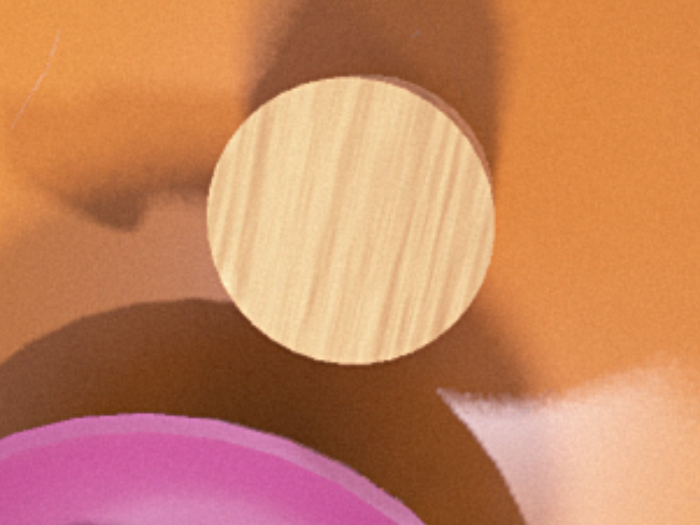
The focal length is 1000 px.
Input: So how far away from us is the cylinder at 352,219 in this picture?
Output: Approx. 160 mm.
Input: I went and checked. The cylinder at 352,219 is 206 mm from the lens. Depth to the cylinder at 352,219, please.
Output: 206 mm.
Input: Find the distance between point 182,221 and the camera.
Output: Approx. 245 mm.
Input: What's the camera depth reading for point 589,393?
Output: Approx. 240 mm.
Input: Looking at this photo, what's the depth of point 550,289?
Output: Approx. 236 mm.
